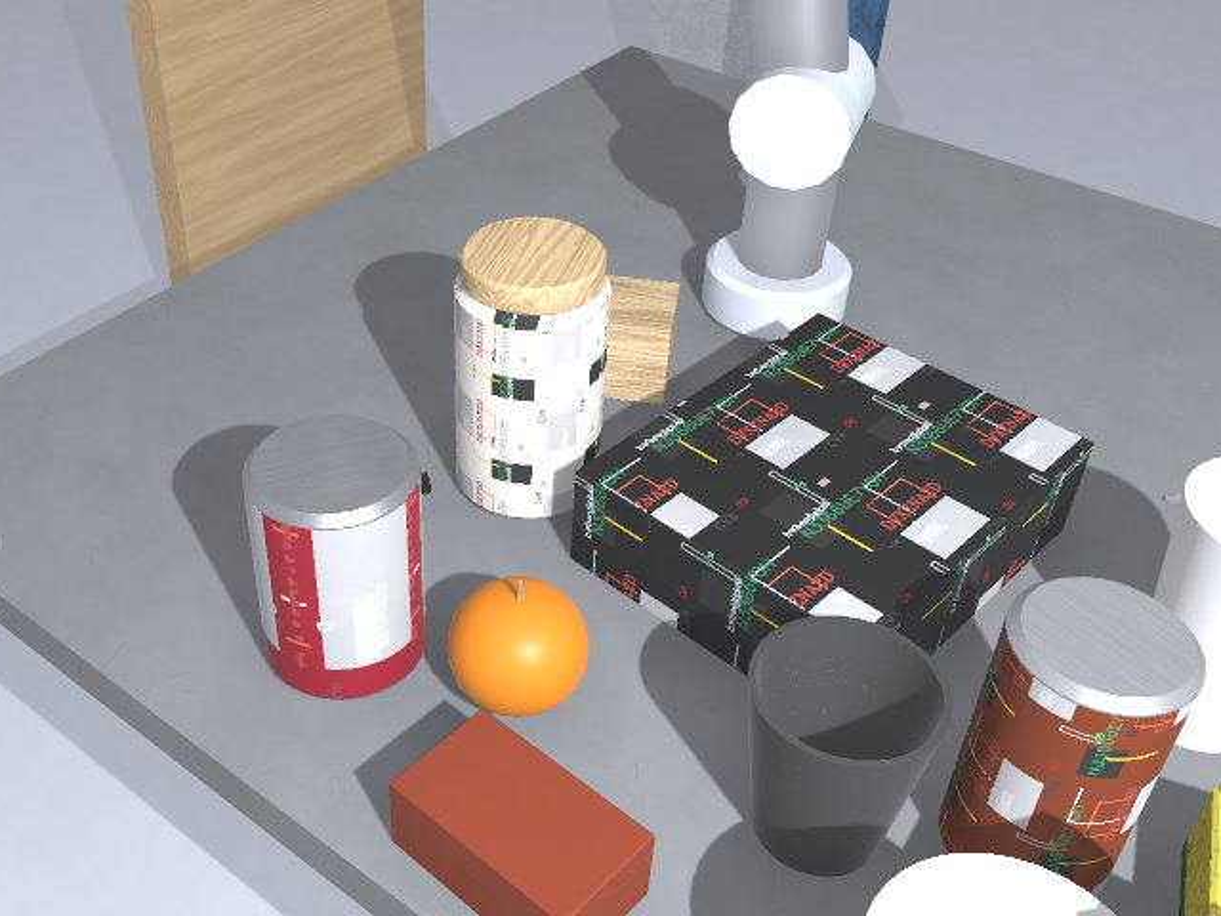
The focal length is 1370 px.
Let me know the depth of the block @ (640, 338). approximately 761 millimetres
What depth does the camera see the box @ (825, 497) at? approximately 634 millimetres
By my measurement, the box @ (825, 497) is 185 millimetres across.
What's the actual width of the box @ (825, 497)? 185 millimetres
